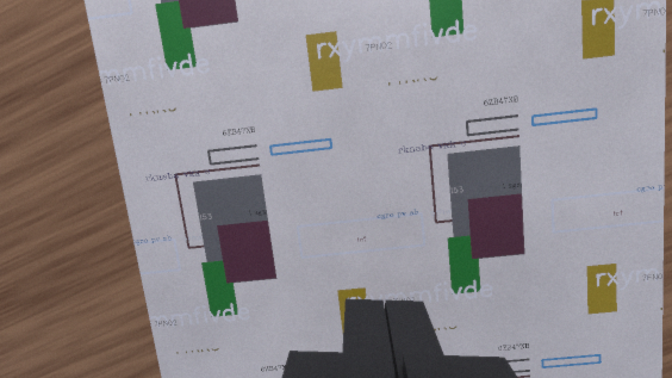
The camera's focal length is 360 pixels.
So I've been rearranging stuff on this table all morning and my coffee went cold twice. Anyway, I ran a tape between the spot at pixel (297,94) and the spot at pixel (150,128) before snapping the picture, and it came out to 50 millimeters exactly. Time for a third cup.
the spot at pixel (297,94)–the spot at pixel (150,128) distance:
50 millimeters.
